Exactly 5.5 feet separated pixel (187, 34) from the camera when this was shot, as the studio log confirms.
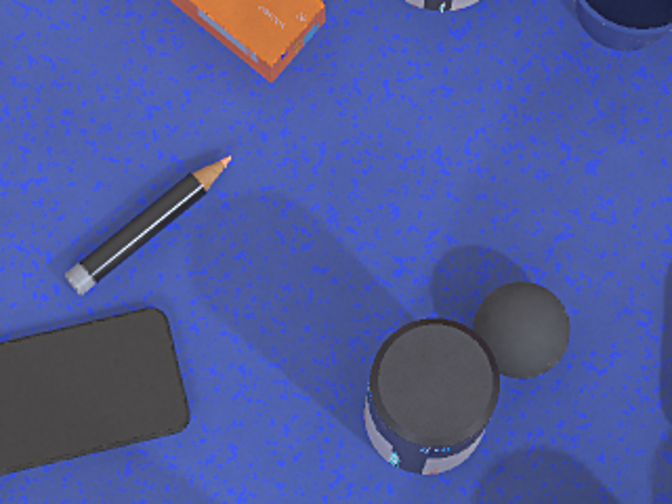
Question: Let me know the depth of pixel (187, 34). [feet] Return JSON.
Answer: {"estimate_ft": 5.5}

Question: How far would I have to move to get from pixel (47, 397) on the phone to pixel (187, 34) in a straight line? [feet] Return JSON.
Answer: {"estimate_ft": 0.7}

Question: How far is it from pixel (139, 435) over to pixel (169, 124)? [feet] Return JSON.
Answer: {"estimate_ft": 0.6}

